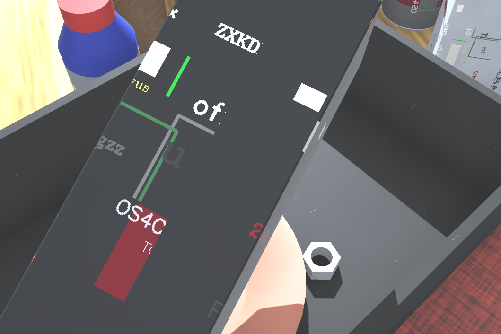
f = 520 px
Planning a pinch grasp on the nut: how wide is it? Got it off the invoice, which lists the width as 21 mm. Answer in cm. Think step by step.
Physical size = 2.1 cm (your figure)
No estimate is needed, so the answer is 2.1 cm.
